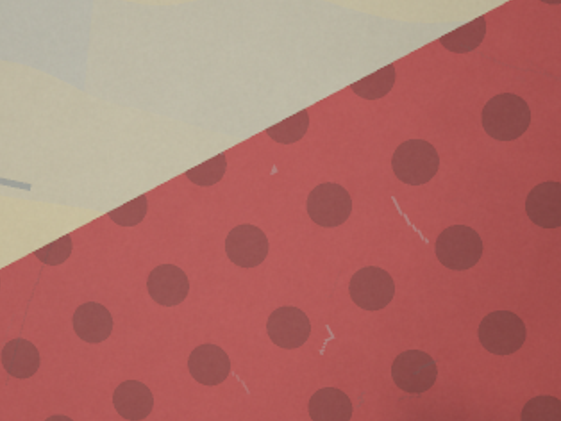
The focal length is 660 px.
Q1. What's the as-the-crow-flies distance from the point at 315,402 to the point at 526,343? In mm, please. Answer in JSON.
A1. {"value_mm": 46}

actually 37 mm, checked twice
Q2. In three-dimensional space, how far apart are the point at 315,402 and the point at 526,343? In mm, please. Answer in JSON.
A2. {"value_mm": 37}

